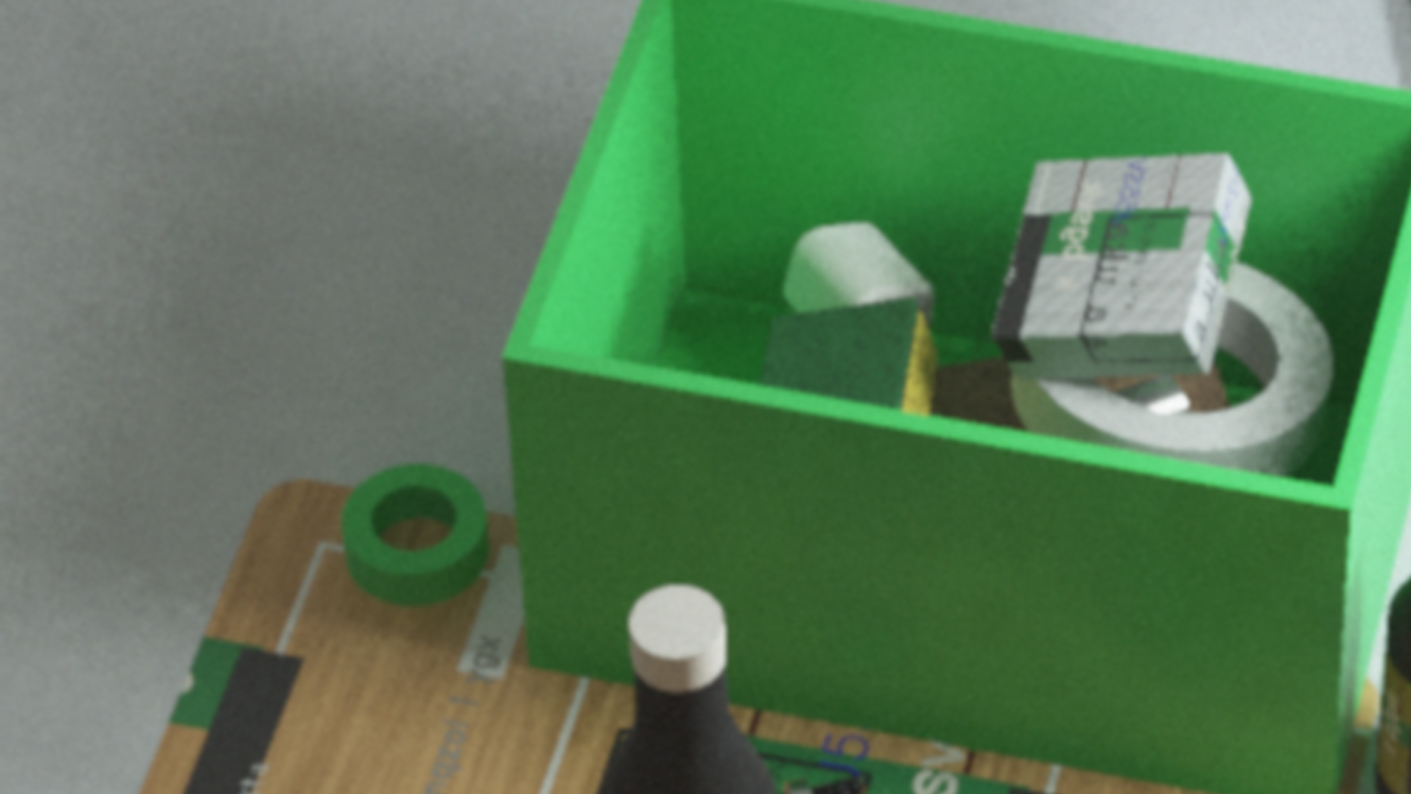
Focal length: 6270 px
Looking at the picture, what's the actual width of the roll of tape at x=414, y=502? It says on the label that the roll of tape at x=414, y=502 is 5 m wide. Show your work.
5 m can't be right, so I'll go by the picture.
Distance ≈ 231.6 cm
Edges: (344, 535), (486, 535)
Apparent span = 486 - 344 = 142 px
Real span = distance × apparent span / focal length = 231.6 × 142 / 6270 = 5.2 cm
